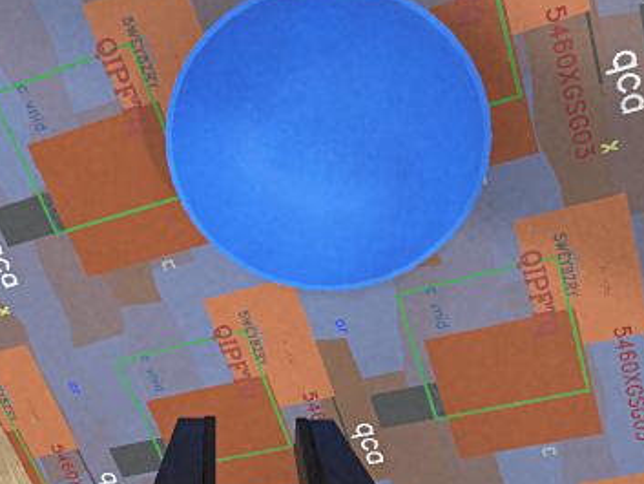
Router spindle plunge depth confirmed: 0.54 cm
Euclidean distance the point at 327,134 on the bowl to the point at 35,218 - 17.8 cm
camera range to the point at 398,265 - 40.1 cm
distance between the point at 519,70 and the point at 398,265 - 11.1 cm
